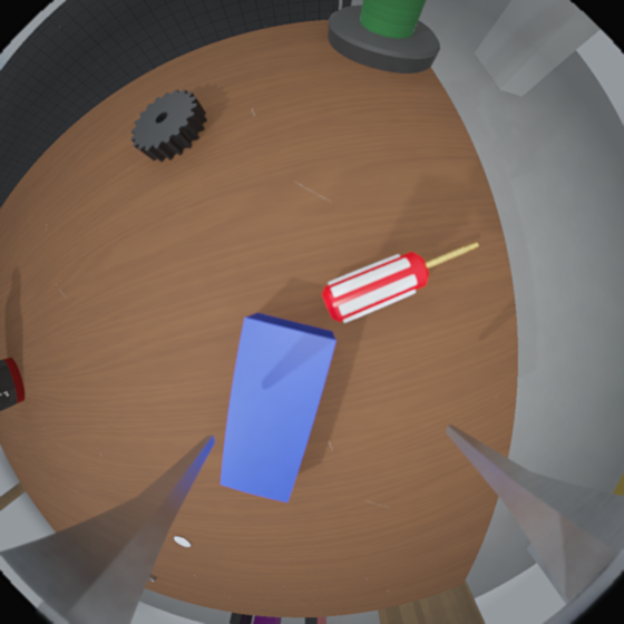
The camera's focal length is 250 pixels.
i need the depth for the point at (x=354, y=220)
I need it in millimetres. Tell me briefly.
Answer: The camera depth at the point at (x=354, y=220) is 131 millimetres.
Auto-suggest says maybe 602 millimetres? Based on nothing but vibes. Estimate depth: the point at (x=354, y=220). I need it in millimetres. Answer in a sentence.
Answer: The z-distance from the camera to the point at (x=354, y=220) is 131 millimetres.
